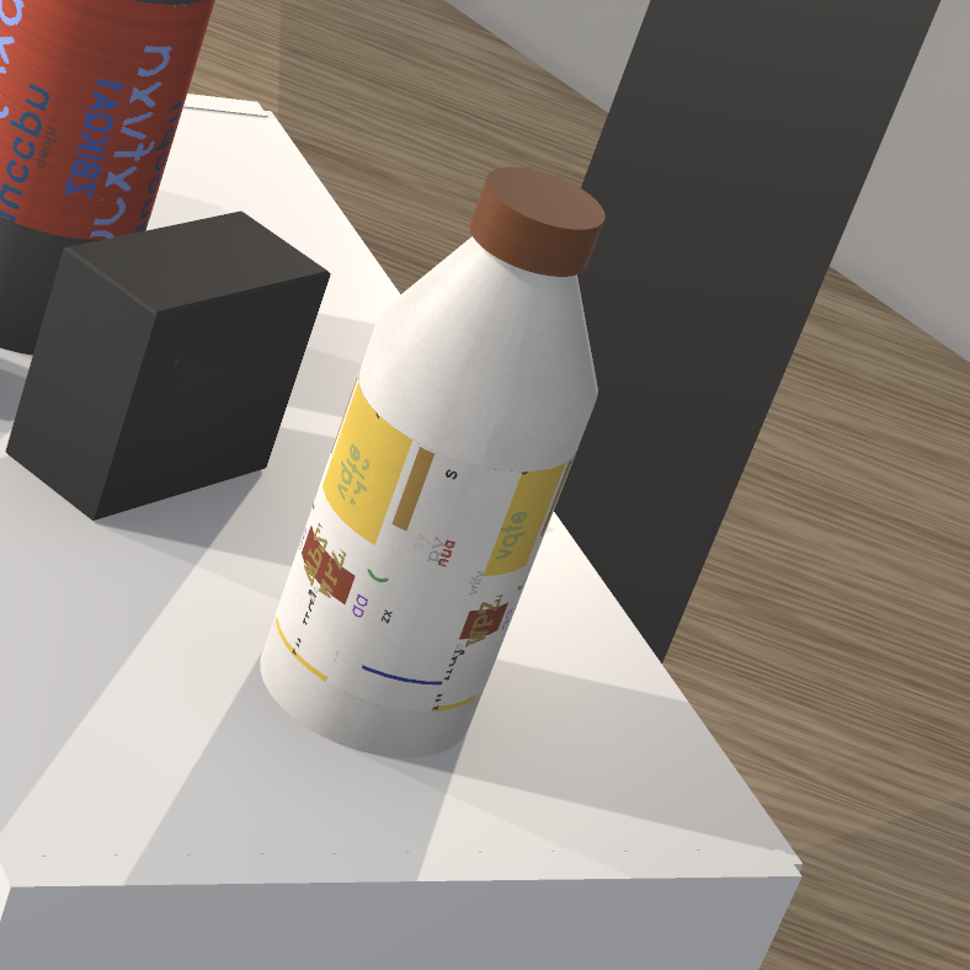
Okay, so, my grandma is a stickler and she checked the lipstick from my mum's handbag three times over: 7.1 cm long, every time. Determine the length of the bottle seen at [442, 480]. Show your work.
Depth ≈ 78.0 cm
Edge pixels: (349, 747), (551, 175)
Size in the image = sqrt((551 - 349)^2 + (747 - 175)^2) = 607 px
Focal length ≈ 3150 px
True size = depth * size in the image / focal length = 78.0 * 607 / 3150 = 15.0 cm
